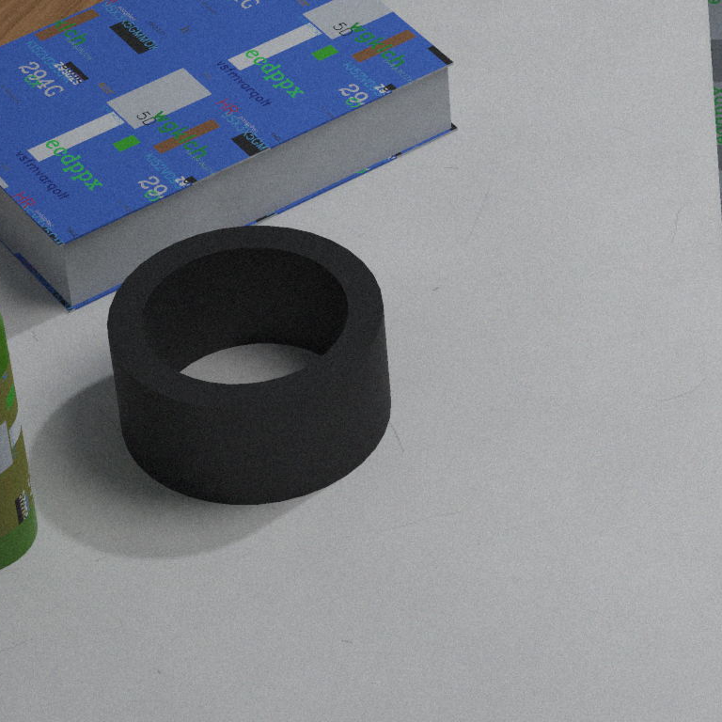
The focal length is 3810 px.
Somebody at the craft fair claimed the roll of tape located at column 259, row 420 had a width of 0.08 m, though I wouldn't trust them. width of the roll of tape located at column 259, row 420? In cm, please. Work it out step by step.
Depth: about 138.9 cm
Edges: (114, 382), (387, 348)
Apparent size = sqrt((387 - 114)^2 + (382 - 348)^2) = 275 px
Actual size = depth * apparent size / focal length = 138.9 * 275 / 3810 = 10.0 cm
